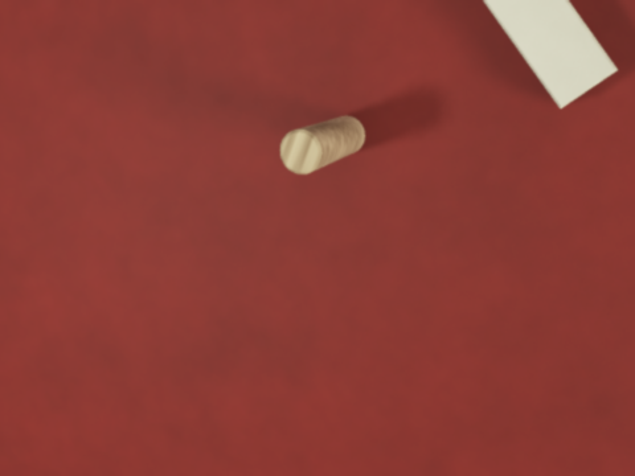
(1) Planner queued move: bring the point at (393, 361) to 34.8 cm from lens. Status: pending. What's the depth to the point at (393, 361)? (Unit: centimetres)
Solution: 40.5 cm.
